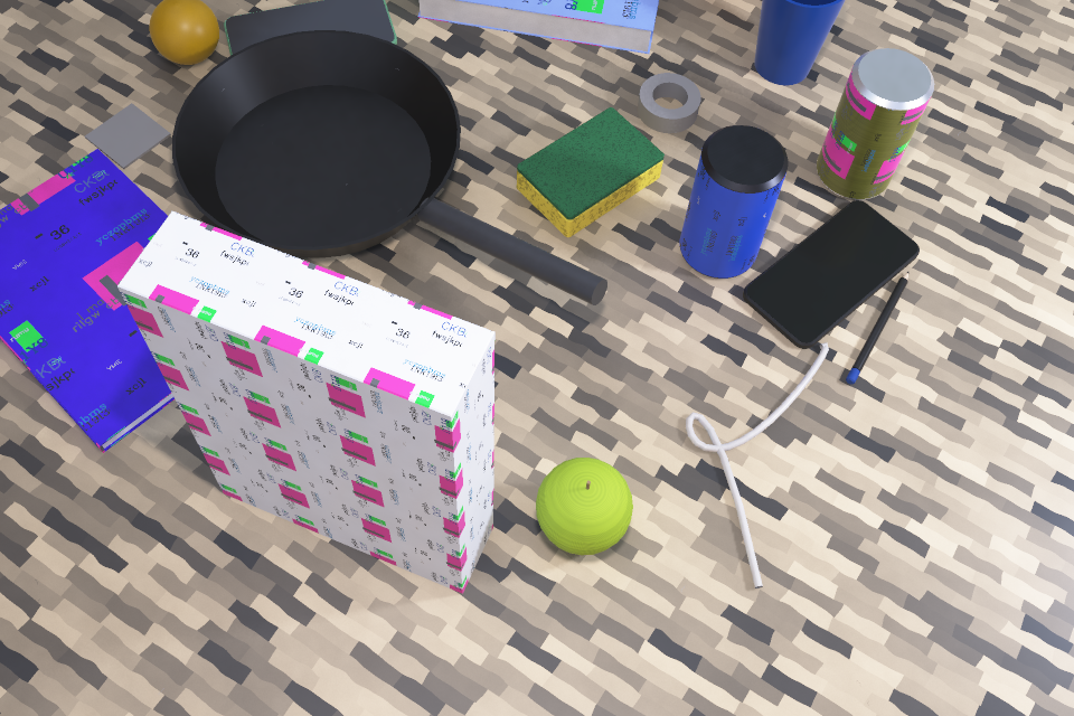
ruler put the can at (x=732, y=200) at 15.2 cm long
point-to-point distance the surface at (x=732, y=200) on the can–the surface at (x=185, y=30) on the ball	59.3 cm.
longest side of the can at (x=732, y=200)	15.2 cm.
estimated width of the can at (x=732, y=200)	7.4 cm.
